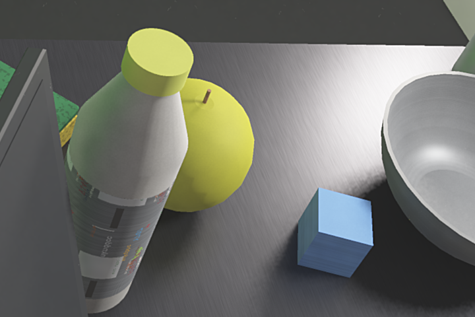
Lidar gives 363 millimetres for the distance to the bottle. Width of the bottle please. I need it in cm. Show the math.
Depth ≈ 36.3 cm (given)
Edges: (68, 147), (170, 190)
Size in the image = √((170 - 68)² + (190 - 147)²) = 111 px
Focal length ≈ 920 px
True size = depth · size in the image / focal length = 36.3 · 111 / 920 = 4.4 cm
